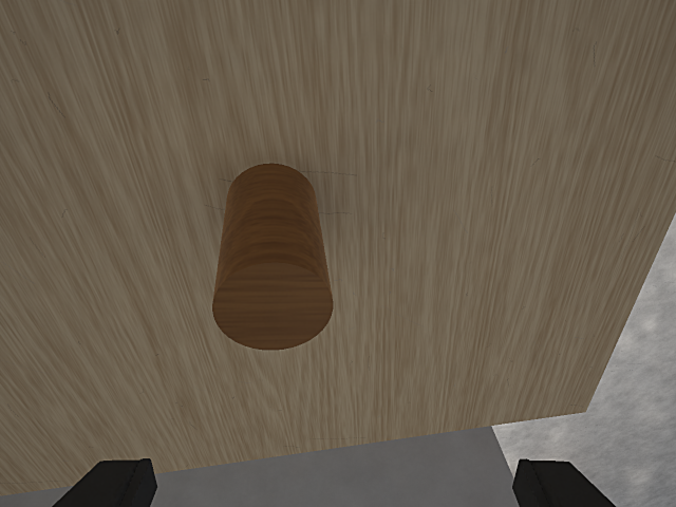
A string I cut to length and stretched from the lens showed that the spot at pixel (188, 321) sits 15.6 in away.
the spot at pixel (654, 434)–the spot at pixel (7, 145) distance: 128.9 in.
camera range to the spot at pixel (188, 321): 15.6 in.
